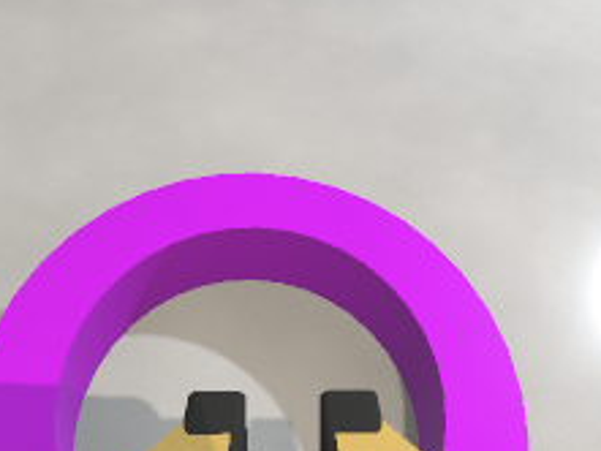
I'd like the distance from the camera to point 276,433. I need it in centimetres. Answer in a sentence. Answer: The camera sees point 276,433 at a depth of 16.7 centimetres.
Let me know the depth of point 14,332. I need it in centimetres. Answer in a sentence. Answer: Seen from the camera, point 14,332 lies at a depth of 14.8 centimetres.
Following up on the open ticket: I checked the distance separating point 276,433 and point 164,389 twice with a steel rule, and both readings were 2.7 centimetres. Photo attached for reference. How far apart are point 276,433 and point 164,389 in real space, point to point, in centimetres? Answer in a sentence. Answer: Taking depth into account, point 276,433 and point 164,389 are 2.7 centimetres apart.
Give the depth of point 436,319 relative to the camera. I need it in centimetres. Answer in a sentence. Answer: Measured from the camera, point 436,319 is 15.8 centimetres away.
